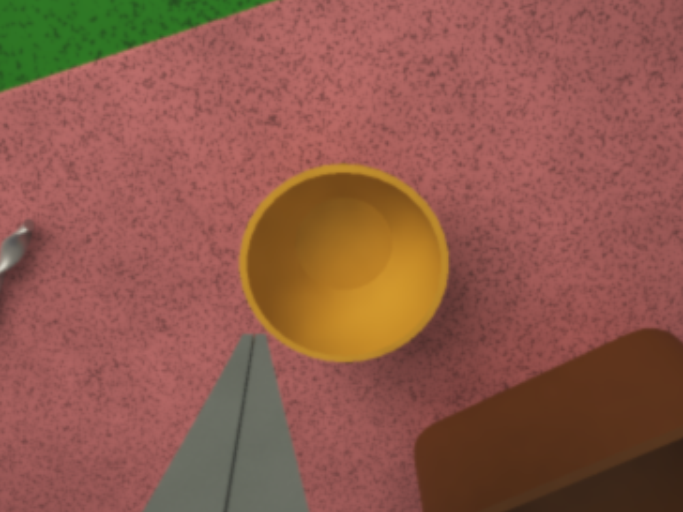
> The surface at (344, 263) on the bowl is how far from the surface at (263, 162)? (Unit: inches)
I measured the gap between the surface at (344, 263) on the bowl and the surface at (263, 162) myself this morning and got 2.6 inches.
2.6 inches.
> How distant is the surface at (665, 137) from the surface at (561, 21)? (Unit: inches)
3 inches.
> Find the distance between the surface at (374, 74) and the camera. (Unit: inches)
11.3 inches.
